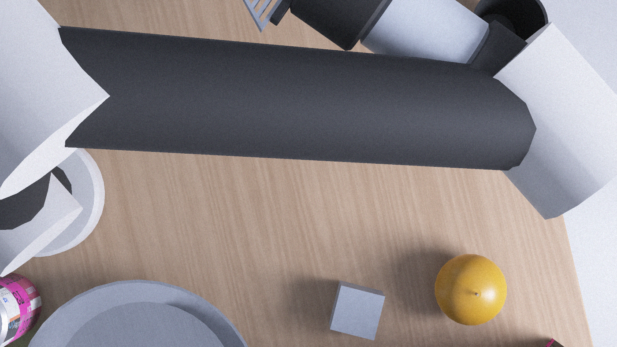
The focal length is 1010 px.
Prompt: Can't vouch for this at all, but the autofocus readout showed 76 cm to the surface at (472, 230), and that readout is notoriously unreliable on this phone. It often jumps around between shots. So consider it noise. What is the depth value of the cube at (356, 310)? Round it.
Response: roughly 98 cm

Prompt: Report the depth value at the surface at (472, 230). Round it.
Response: roughly 102 cm

